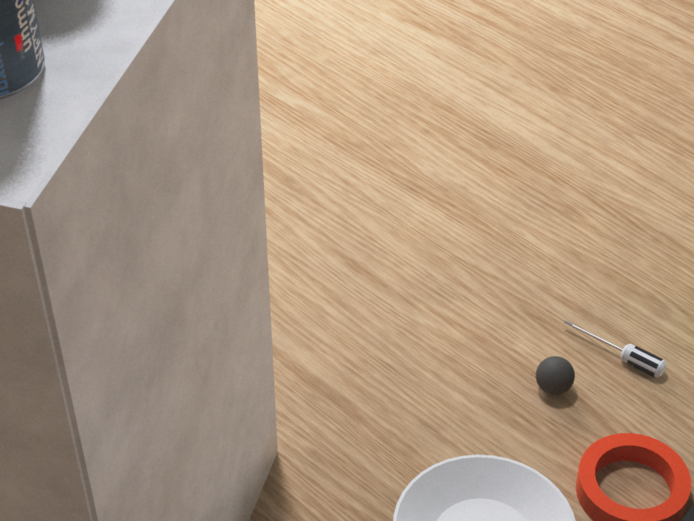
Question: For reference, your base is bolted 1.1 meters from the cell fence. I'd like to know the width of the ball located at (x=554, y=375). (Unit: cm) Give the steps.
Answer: Distance from the camera ≈ 136.3 cm
Edge pixels: (535, 375), (574, 375)
Size in pixels = 574 − 535 = 39 px
Focal length ≈ 1350 px
True size = distance from the camera × size in pixels ÷ focal length = 136.3 × 39 ÷ 1350 = 3.9 cm
